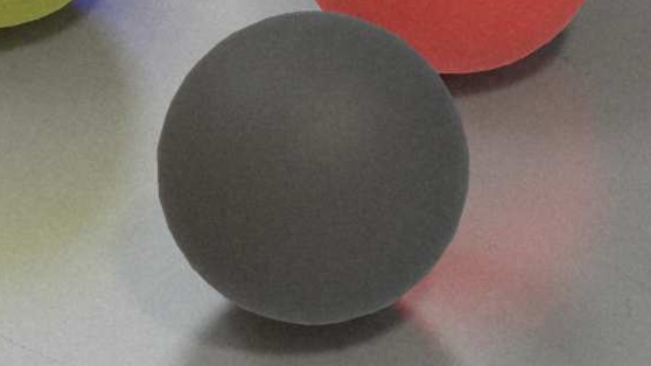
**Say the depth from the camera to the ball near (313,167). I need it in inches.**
35.5

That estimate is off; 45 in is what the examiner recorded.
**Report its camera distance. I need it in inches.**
45

